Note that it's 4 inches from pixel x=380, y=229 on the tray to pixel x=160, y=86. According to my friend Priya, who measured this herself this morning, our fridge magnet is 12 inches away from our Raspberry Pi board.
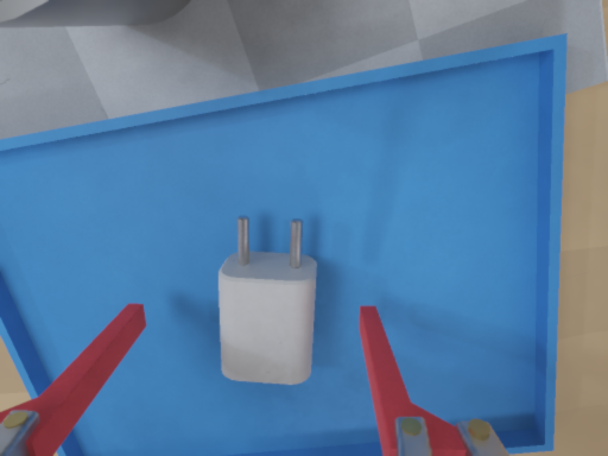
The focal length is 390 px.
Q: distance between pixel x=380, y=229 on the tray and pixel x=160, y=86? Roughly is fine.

4 inches.

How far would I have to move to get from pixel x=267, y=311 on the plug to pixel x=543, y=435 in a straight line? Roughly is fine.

6 inches.

